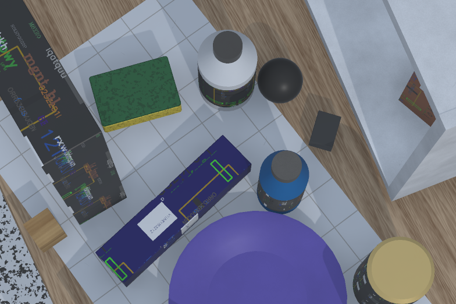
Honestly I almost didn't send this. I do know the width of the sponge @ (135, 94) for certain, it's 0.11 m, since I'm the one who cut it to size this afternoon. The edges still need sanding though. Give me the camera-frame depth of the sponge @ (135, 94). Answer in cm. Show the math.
Real size = 11.0 cm, as given
Edge pixels: (96, 105), (174, 83)
Apparent size = √((174 − 96)² + (105 − 83)²) = 81 px
Focal length ≈ 1100 px
Depth = focal length × real size ÷ apparent size = 1100 × 11.0 ÷ 81 = 149.4 cm
